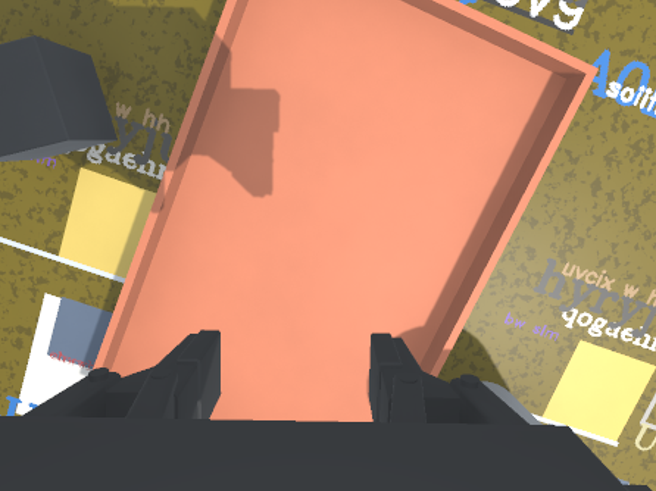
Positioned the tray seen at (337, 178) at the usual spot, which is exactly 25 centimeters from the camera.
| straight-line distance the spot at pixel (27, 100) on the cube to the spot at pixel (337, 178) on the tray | 15.7 centimeters. |
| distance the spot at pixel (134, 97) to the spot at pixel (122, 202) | 6.2 centimeters. |
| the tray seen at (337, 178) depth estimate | 25 centimeters. |
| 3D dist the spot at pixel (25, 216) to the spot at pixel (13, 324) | 7.1 centimeters. |
